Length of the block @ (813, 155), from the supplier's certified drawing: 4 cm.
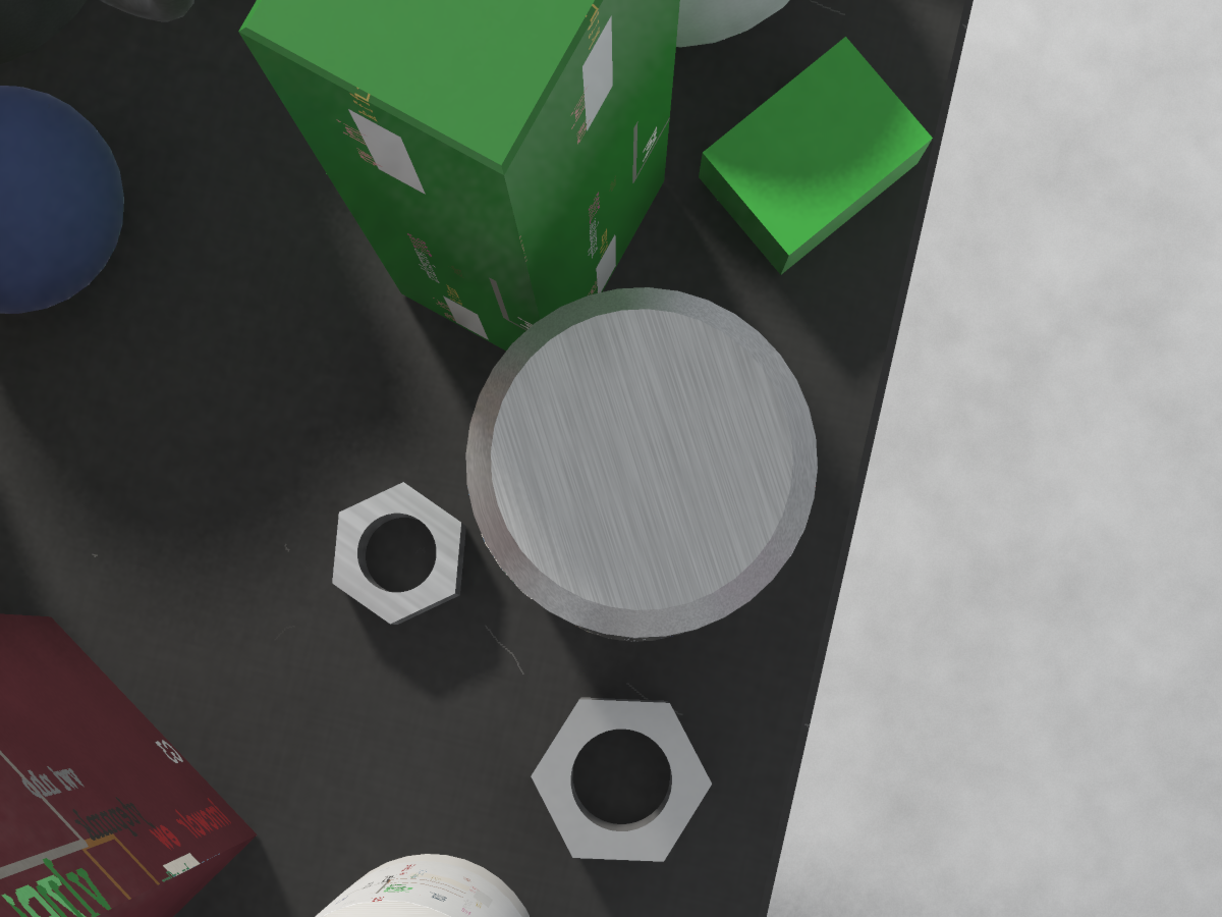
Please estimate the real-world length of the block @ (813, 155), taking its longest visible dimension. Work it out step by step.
True size ≈ 4.0 cm (from the question)
Answer: 4.0 cm
